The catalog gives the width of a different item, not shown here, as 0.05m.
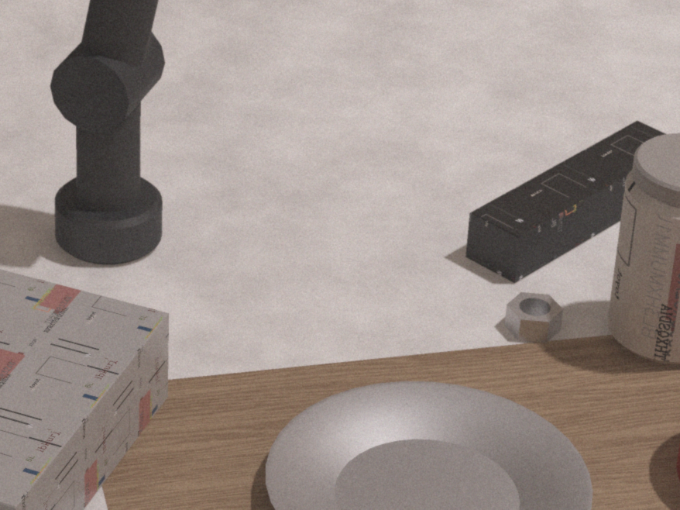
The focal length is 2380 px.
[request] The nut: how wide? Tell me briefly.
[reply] Somewhere near 0.04m.
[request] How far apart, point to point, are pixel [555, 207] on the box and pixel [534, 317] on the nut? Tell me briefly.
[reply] Roughly 0.11m.
